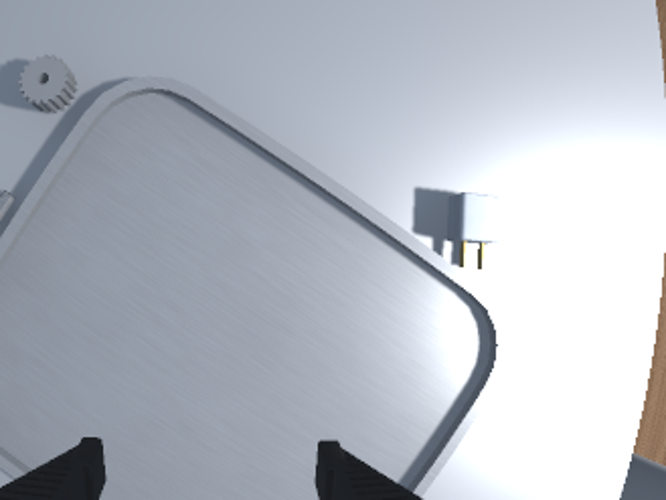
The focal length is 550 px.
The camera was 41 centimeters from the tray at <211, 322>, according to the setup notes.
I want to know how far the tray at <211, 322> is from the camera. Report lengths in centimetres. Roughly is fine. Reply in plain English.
41 centimeters.
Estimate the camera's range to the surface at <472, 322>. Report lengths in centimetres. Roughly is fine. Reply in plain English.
That's 45 centimeters.
